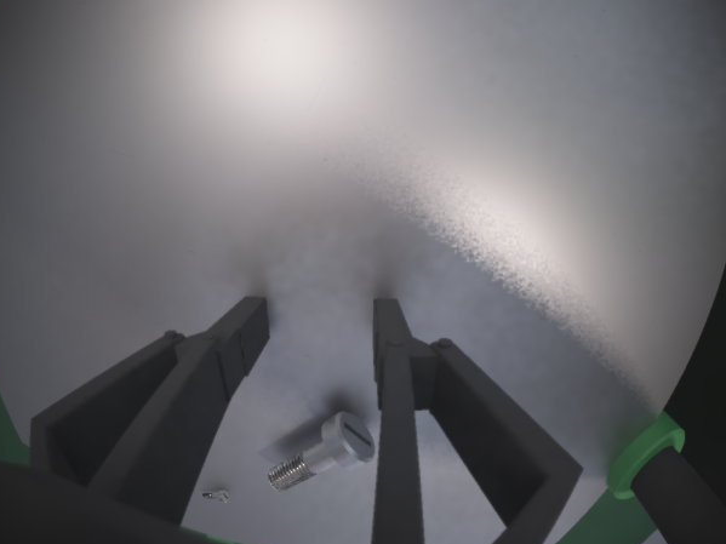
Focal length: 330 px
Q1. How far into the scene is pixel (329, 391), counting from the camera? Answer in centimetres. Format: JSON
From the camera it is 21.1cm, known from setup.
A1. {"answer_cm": 21.1}

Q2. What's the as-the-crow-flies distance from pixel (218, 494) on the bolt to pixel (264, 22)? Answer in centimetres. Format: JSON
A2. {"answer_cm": 36.8}

